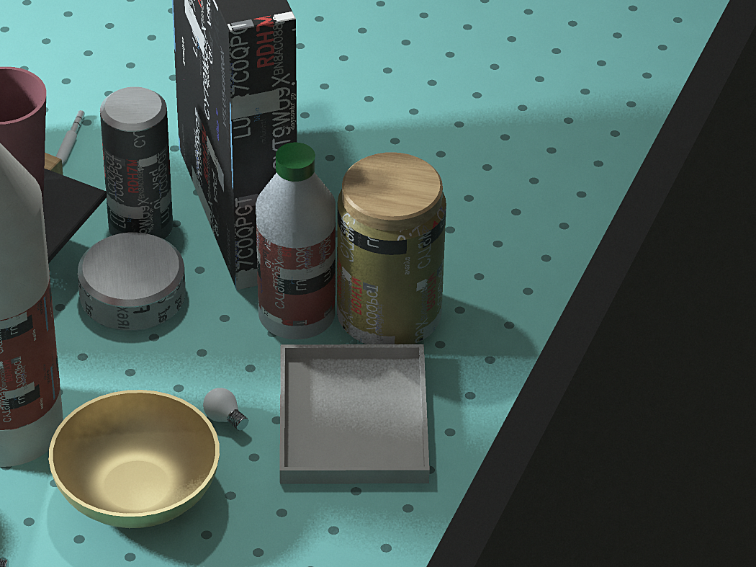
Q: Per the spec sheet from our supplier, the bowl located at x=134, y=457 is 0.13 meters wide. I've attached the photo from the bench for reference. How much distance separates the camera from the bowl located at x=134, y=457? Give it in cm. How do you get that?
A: Real span ~ 13.0 cm (as stated)
Edges: (49, 458), (218, 458)
Apparent span = 218 - 49 = 169 px
Focal length ~ 2730 px
Distance = focal length * real span / apparent span = 2730 * 13.0 / 169 = 210.0 cm
